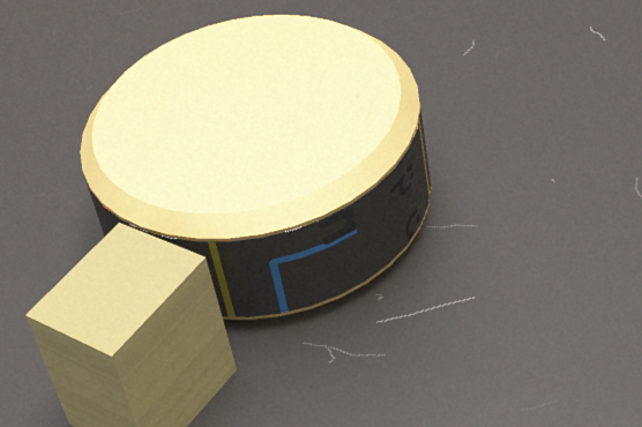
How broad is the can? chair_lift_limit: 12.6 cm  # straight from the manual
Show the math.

Depth ≈ 34.8 cm
Opposite edges: (90, 191), (425, 143)
Apparent size = √((425 − 90)² + (191 − 143)²) = 338 px
Focal length ≈ 1450 px
Physical size = depth × apparent size / focal length = 34.8 × 338 / 1450 = 8.1 cm
